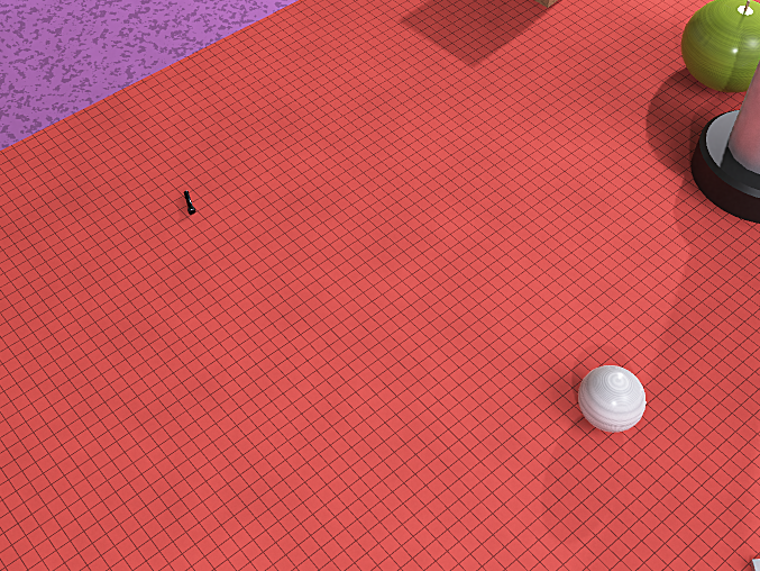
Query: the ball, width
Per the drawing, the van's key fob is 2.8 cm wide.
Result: 4.1 cm.
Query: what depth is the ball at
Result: 74.3 cm.
